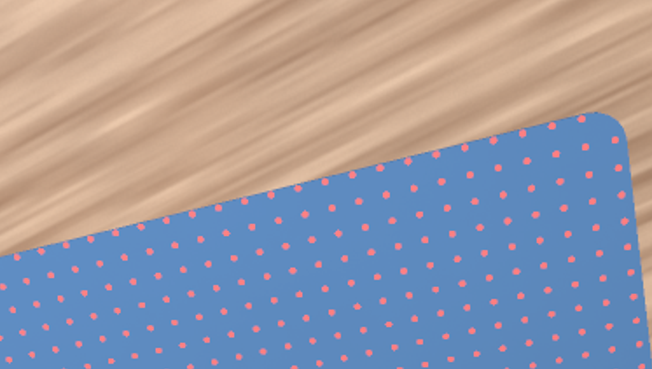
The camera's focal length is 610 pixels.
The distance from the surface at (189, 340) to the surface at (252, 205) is 57mm.
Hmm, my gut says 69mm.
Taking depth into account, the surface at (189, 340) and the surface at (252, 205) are 57mm apart.
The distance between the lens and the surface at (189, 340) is 219mm.
